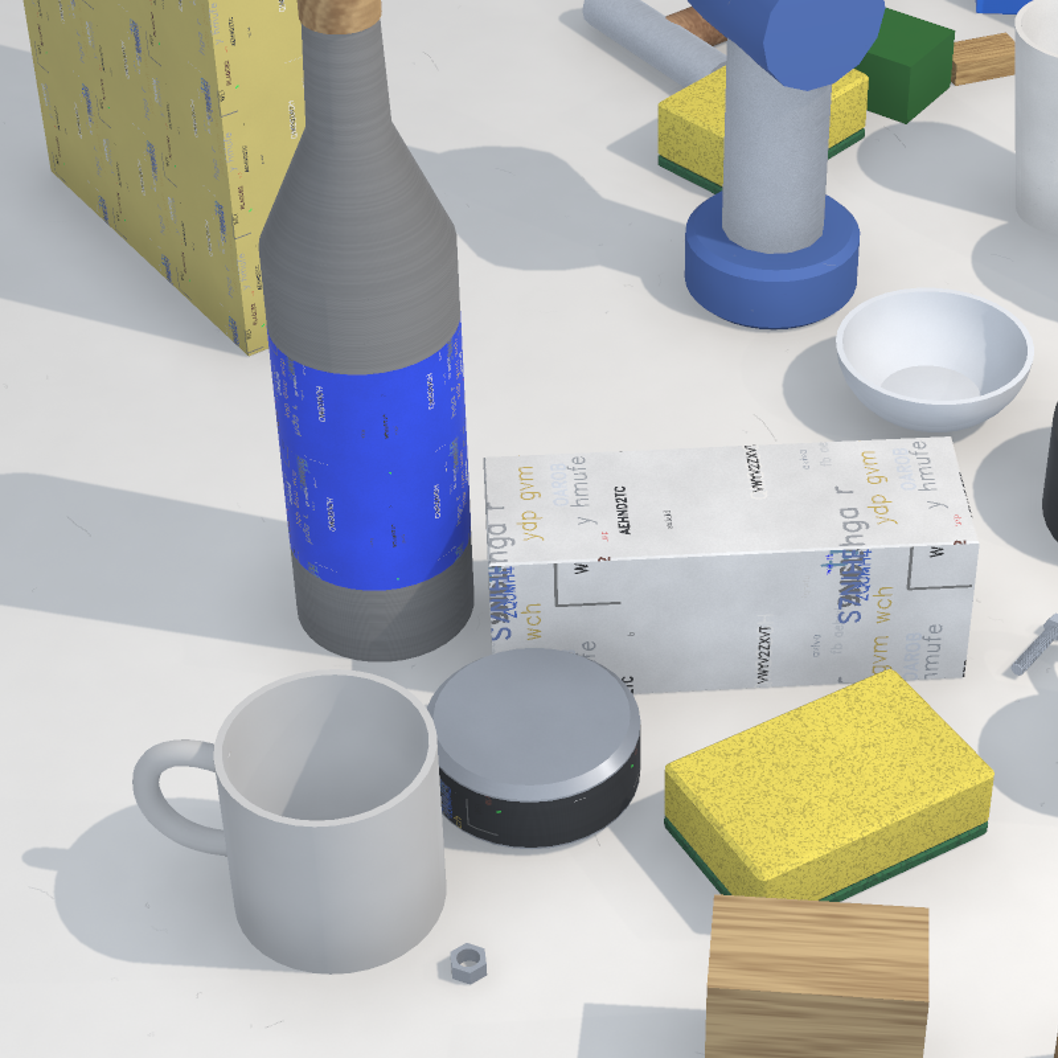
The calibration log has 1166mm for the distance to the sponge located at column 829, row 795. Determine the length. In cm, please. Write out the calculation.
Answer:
Depth = 116.6 cm (as stated)
Edges: (691, 859), (965, 741)
Size in the image = sqrt((965 - 691)^2 + (859 - 741)^2) = 298 px
Focal length ≈ 2670 px
Real size = depth * size in the image / focal length = 116.6 * 298 / 2670 = 13.0 cm
